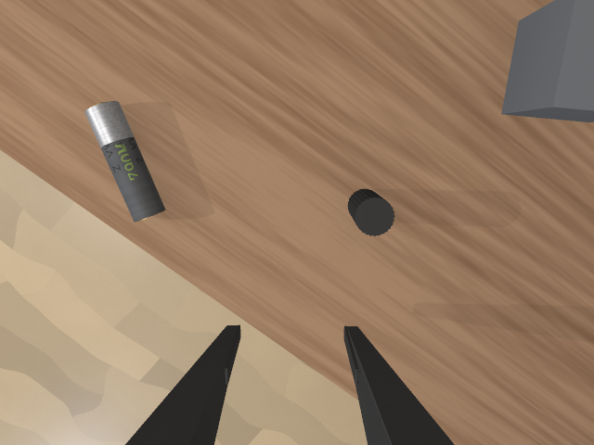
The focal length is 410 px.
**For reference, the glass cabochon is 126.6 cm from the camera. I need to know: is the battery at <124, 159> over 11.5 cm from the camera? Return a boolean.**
true

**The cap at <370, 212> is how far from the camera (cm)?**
15.5 cm

